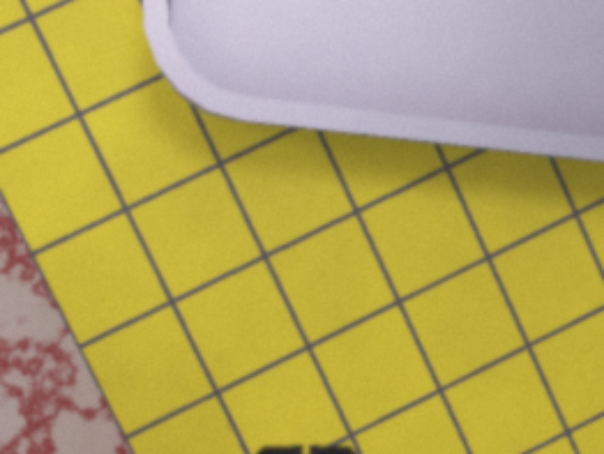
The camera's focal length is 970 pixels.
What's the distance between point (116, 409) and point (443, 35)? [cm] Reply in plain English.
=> Around 13 cm, point to point.
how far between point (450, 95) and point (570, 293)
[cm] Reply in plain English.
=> Estimated: 7 cm.
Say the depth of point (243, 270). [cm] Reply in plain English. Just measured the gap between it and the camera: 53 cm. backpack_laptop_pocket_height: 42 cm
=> Using the given value, 53 cm.
